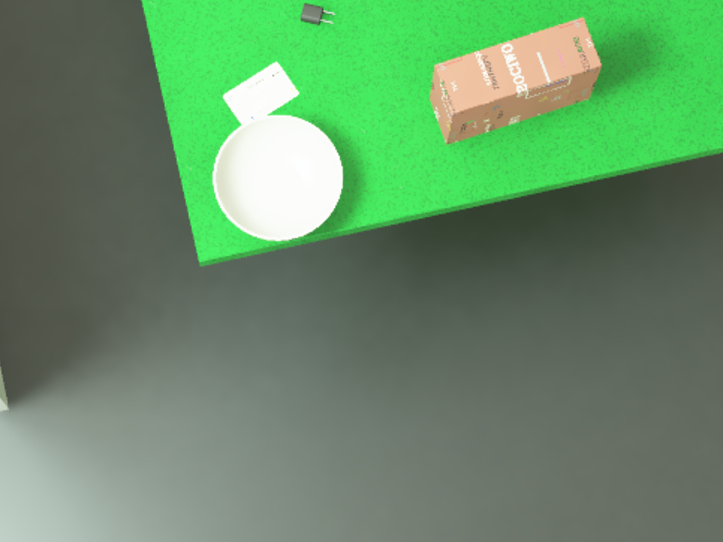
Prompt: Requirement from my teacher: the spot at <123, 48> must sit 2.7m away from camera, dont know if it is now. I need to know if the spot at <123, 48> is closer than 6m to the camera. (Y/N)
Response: Y.

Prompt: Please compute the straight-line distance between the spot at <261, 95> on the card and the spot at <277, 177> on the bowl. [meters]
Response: Around 0.1m.

